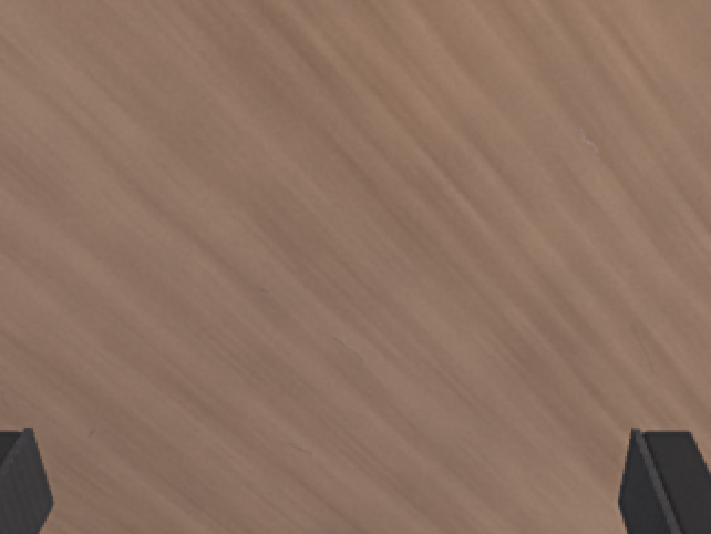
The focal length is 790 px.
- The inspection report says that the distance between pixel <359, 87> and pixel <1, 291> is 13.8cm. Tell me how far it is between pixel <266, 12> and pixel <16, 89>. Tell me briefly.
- Straight line: 7.8cm.
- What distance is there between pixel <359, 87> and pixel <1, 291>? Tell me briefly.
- Straight line: 13.8cm.
